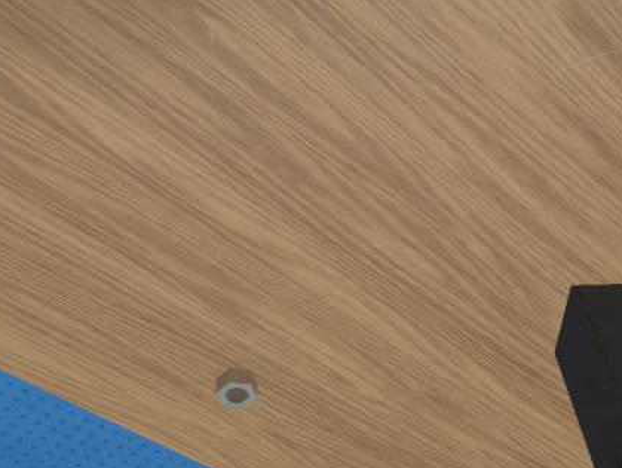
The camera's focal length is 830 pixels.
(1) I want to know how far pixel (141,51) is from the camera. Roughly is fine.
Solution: 42 cm
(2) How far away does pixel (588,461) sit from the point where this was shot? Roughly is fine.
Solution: 68 cm
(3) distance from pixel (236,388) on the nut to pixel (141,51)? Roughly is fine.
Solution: 26 cm
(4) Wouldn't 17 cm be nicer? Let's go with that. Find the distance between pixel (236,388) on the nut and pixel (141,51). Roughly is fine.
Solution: 26 cm
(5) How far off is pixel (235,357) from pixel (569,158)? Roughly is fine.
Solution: 25 cm
